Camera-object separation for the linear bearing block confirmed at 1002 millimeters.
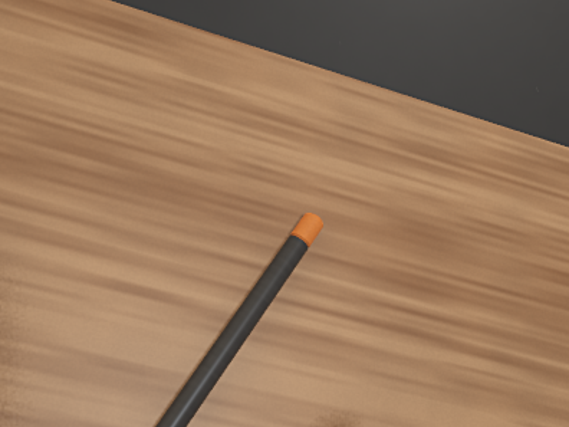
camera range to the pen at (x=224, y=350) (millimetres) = 247
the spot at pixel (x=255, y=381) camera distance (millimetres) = 255
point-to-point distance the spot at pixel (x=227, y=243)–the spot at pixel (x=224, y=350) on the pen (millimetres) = 38
